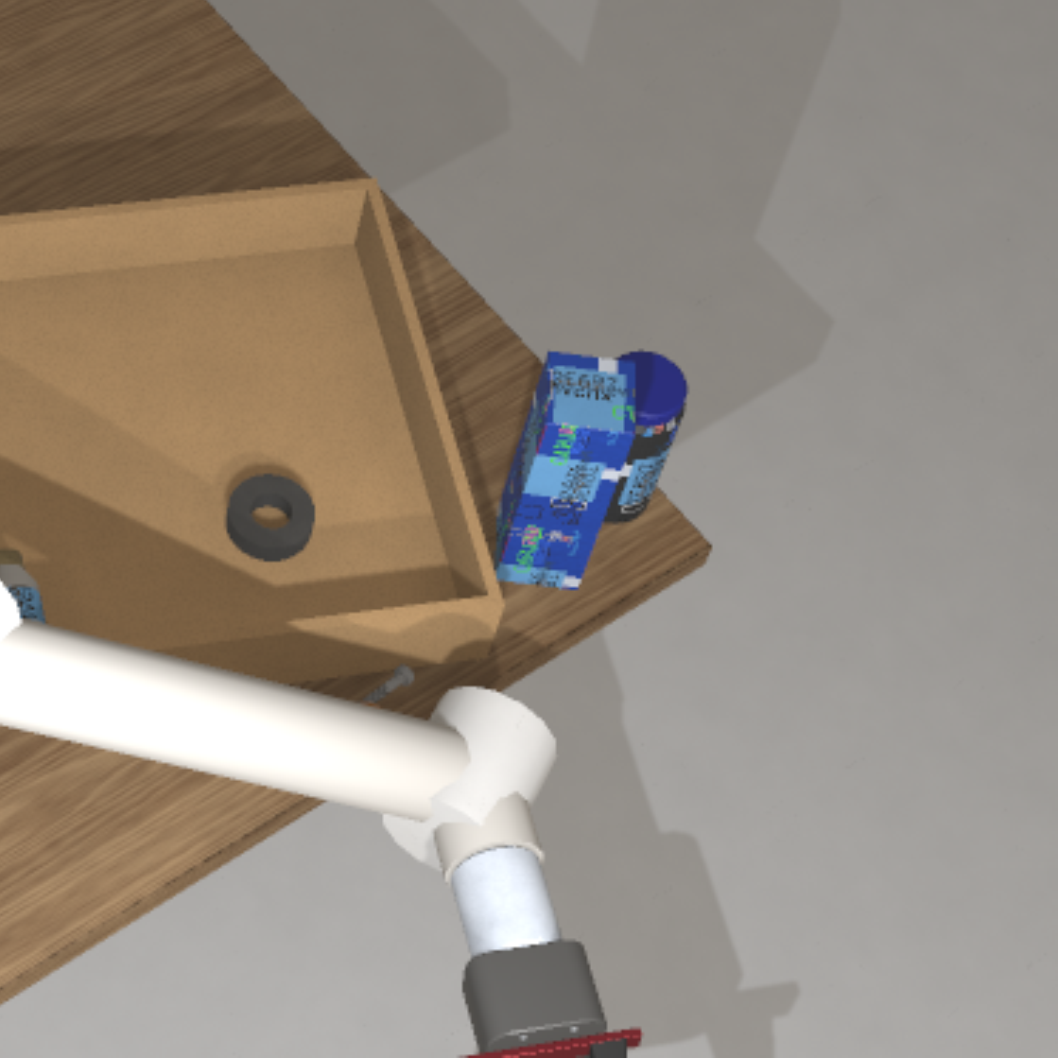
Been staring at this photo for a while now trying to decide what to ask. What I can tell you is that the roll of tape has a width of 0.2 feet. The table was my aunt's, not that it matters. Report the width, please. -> 0.2 feet.
